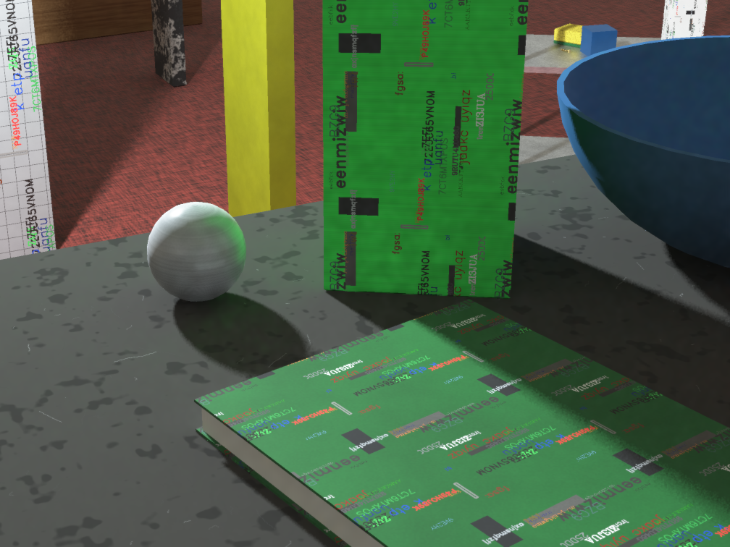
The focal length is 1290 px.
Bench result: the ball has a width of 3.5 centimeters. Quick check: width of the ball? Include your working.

Actual span ~ 3.5 cm (as stated)
No estimate is needed, so the answer is 3.5 cm.
